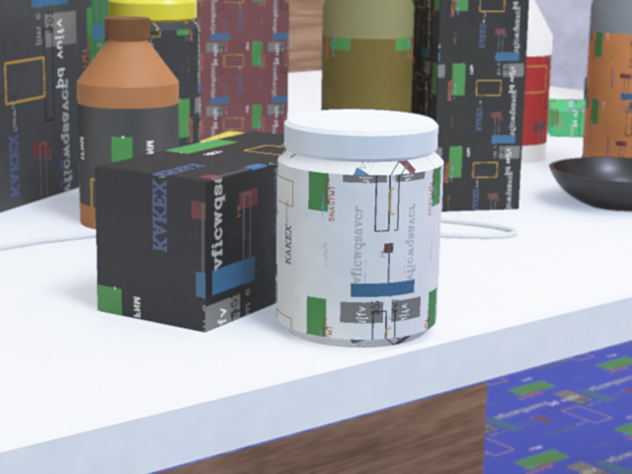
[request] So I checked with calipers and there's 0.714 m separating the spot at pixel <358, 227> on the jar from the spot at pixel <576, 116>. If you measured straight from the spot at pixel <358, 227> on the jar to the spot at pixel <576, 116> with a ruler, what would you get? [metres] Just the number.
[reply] 0.714
